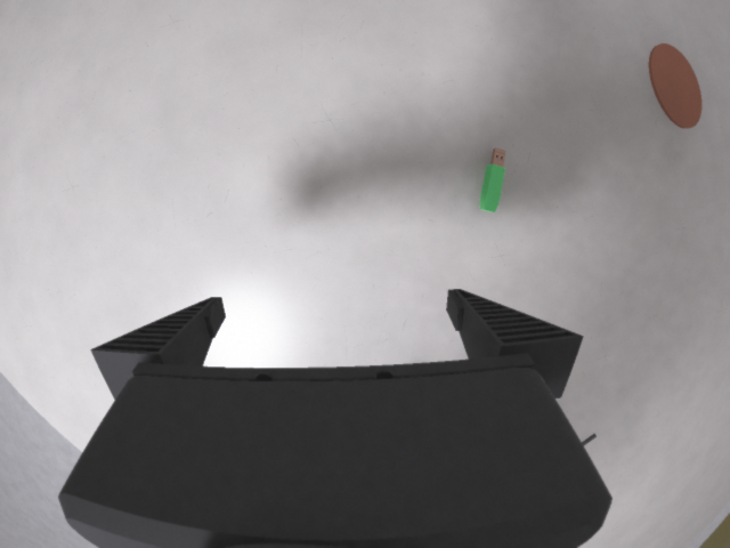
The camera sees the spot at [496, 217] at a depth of 23.7 cm.
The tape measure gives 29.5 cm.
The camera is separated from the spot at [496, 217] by 29.5 cm.
